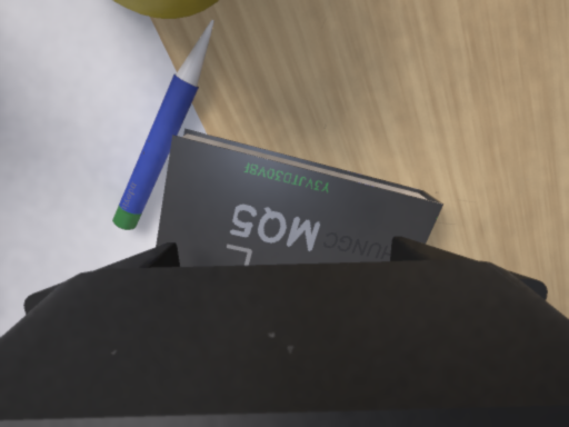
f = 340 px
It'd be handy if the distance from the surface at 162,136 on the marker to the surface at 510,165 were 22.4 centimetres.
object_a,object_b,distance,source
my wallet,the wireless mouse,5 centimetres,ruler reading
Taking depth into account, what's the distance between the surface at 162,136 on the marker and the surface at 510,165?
Around 17.1 centimetres.

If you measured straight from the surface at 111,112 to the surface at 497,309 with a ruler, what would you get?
Around 16.3 centimetres.

